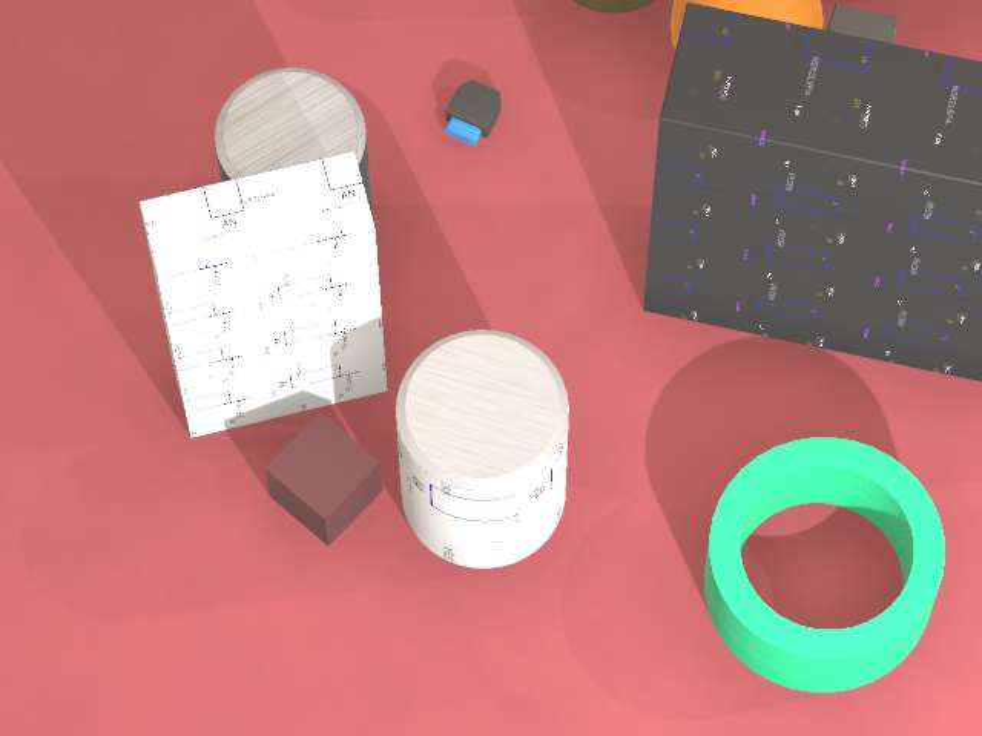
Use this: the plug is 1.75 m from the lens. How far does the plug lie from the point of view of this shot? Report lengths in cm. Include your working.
Distance from the camera = 175.0 cm (given)
No estimate is needed, so the answer is 175.0 cm.
